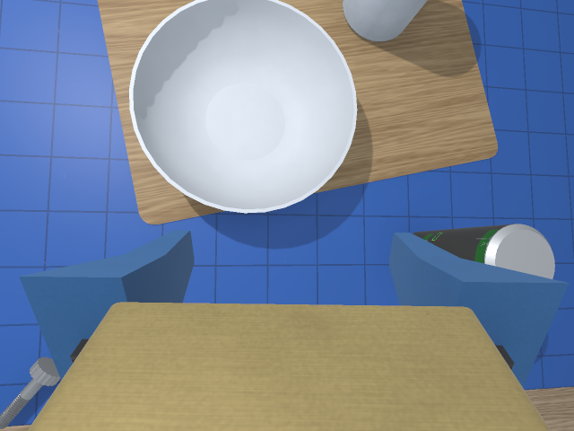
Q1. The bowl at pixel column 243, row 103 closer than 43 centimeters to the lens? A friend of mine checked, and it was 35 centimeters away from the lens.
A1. Yes

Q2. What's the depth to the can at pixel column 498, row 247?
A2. 24 centimeters

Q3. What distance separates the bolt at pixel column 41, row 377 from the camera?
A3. 29 centimeters

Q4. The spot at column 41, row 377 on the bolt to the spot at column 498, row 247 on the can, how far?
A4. 36 centimeters

